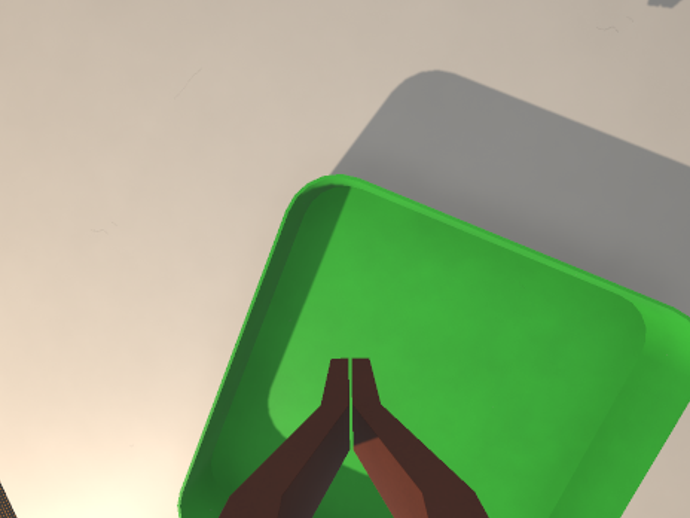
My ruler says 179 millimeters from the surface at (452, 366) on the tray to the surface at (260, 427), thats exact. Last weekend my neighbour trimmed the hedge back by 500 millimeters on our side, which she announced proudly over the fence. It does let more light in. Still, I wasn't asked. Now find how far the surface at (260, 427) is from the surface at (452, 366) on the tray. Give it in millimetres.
179 millimeters

